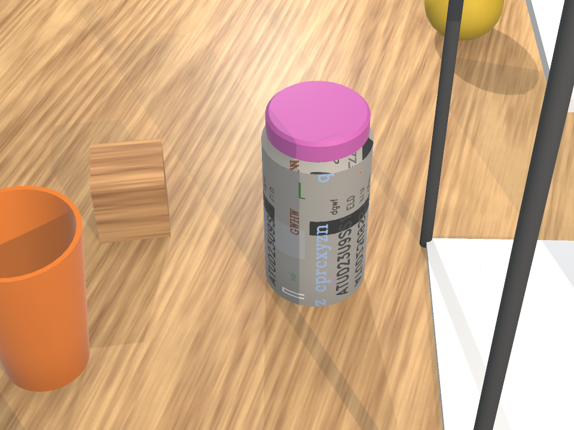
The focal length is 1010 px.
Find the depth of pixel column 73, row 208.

56.5 cm

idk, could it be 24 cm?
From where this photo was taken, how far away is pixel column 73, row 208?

56.5 cm

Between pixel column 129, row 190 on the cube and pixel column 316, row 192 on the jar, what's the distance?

15.1 cm

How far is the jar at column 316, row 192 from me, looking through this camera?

58 cm

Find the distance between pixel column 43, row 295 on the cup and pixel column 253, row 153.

26.3 cm

